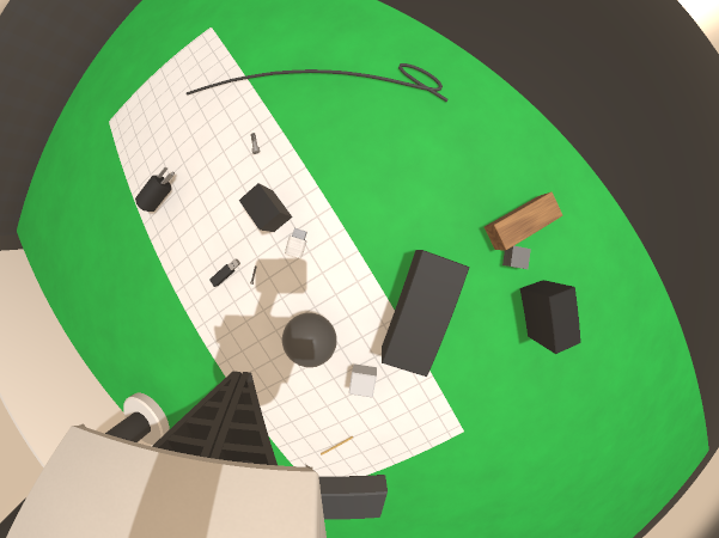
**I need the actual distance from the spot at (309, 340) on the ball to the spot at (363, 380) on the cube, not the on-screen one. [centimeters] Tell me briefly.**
Close to 7.7 cm.

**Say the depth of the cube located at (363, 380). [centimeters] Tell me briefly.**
Around 29.6 cm.

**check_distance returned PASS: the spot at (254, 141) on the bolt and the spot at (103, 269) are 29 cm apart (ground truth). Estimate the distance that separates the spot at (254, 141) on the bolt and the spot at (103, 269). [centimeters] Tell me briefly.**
Using the given value, 29 cm.

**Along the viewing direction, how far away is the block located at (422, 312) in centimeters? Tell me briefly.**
Depth: 24.4 cm.

